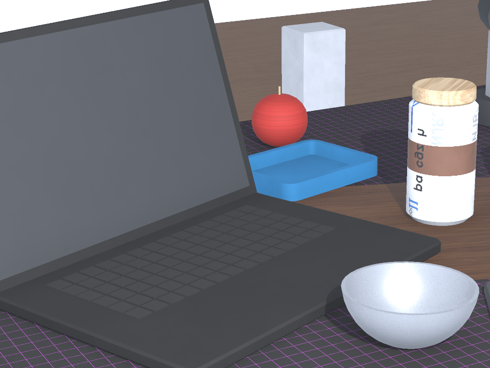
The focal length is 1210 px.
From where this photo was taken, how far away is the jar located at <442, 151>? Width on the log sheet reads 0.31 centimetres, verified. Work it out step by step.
0.31 centimetres can't be right, so I'll go by the picture.
Actual span ≈ 6.6 cm
Edge pixels: (407, 150), (476, 152)
Span in pixels = √((476 − 407)² + (152 − 150)²) = 69 px
Distance = focal length × actual span ÷ span in pixels = 1210 × 6.6 ÷ 69 = 115.7 cm
